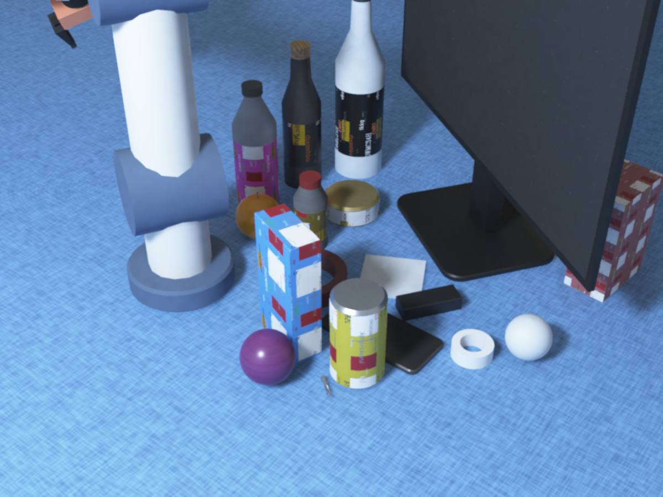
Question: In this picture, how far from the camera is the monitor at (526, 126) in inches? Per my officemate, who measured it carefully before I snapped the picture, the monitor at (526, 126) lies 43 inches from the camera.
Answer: 43 inches

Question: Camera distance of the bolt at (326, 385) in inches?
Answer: approx. 41.5 inches

